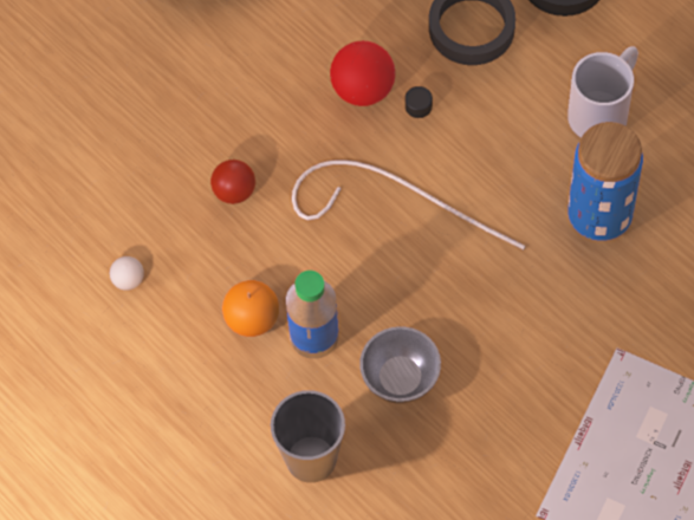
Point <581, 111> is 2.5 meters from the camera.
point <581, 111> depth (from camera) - 2.5 meters
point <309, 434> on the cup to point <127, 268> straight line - 0.26 meters
